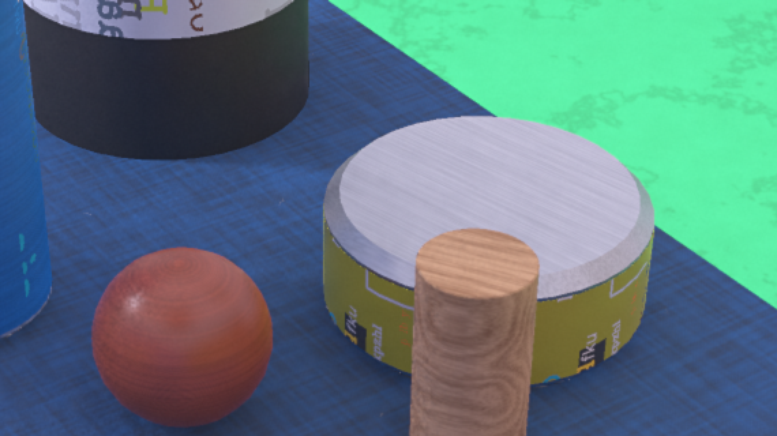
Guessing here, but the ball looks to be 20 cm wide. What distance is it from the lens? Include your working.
Physical span: about 4.2 cm
Edges: (92, 337), (271, 337)
Span in pixels = 271 - 92 = 179 px
Focal length: about 1870 px
Distance = focal length * physical span / span in pixels = 1870 * 4.2 / 179 = 43.9 cm
